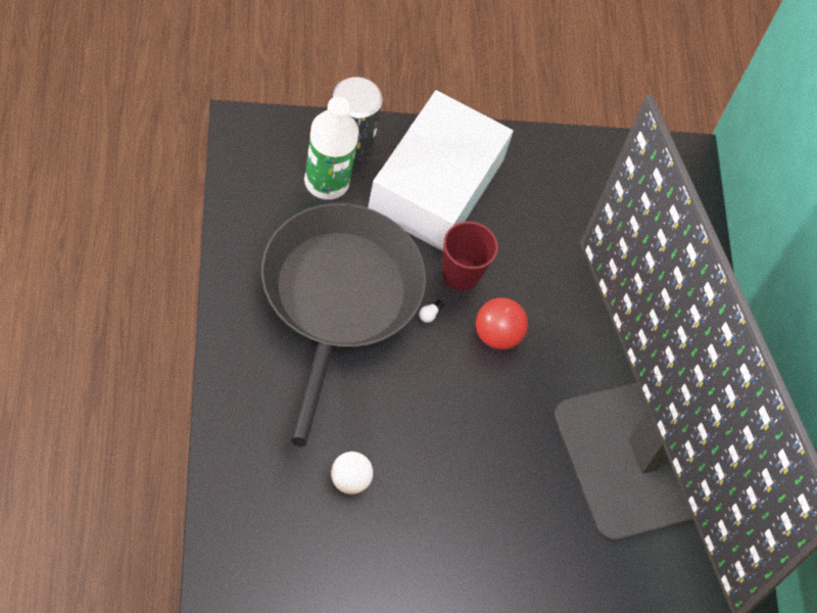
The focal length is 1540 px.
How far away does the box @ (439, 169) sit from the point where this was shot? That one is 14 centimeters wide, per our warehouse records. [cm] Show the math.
True size = 14.0 cm, as given
Edges: (400, 143), (481, 195)
Size in the image = √((481 - 400)² + (195 - 143)²) = 96 px
Depth = focal length × true size / size in the image = 1540 × 14.0 / 96 = 224.6 cm
